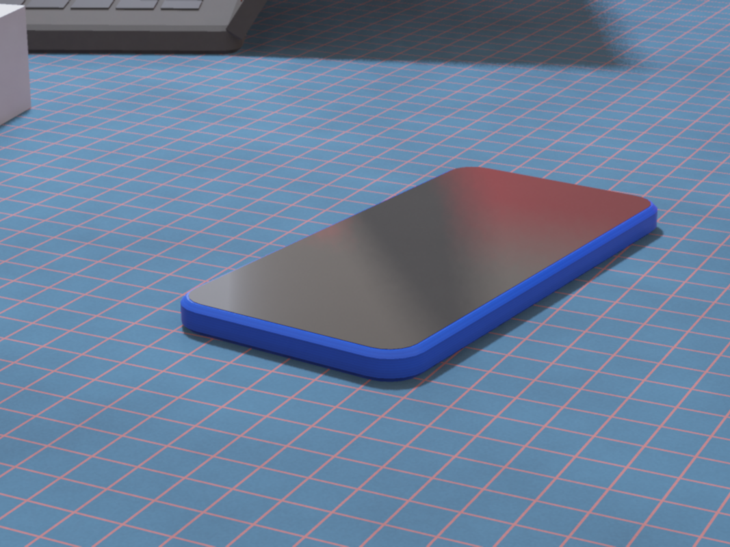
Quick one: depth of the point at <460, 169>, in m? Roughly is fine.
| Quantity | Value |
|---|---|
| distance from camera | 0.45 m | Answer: 0.45
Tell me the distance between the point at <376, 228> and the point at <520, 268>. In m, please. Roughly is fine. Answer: 0.04
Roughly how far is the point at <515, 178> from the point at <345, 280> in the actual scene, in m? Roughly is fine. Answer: 0.08
